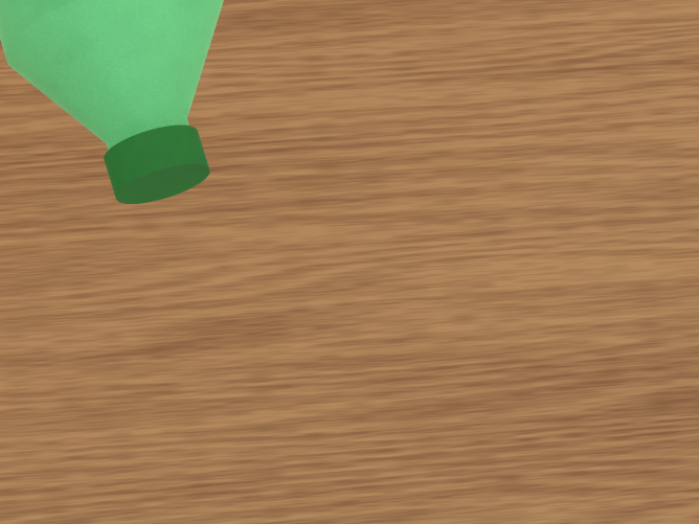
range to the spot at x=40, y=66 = 101 cm.
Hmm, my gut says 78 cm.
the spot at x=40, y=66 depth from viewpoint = 101 cm.
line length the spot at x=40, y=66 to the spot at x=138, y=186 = 5 cm.
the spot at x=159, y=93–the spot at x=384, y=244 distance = 88 cm.
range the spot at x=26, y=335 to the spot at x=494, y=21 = 33 cm.
